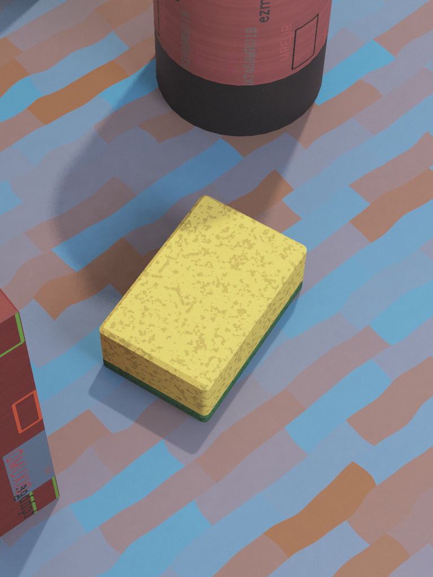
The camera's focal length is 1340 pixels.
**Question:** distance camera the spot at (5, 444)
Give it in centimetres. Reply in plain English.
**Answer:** The camera sees the spot at (5, 444) at a depth of 51 cm.

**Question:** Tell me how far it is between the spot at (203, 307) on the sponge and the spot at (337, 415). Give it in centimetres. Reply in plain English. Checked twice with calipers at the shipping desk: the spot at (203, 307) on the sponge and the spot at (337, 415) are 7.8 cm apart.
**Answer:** The direct distance between the spot at (203, 307) on the sponge and the spot at (337, 415) works out to 7.8 cm.

